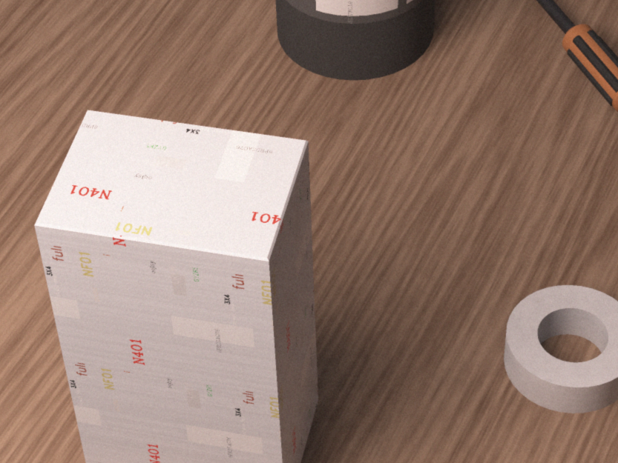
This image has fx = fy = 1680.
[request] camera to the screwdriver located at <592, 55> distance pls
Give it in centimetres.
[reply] 89.4 cm
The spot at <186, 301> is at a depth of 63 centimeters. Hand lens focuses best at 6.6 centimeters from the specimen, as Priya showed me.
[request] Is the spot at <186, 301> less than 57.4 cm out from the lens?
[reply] no
